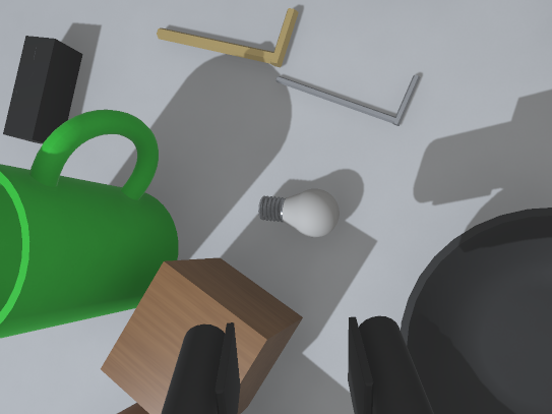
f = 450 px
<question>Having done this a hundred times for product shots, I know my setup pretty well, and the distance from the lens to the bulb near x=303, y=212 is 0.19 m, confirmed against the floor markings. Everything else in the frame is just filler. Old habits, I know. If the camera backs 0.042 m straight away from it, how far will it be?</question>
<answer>That comes to 0.232 m.</answer>
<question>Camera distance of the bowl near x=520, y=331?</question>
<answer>0.176 m from the camera.</answer>
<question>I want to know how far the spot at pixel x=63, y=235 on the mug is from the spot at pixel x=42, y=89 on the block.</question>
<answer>0.121 m</answer>
